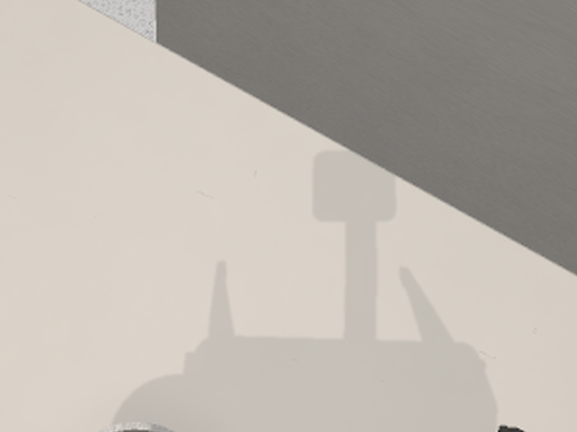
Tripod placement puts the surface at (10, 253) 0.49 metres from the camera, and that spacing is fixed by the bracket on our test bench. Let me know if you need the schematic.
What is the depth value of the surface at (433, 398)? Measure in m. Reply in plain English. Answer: The distance between the lens and the surface at (433, 398) is 0.51 metres.
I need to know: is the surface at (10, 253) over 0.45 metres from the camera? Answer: yes
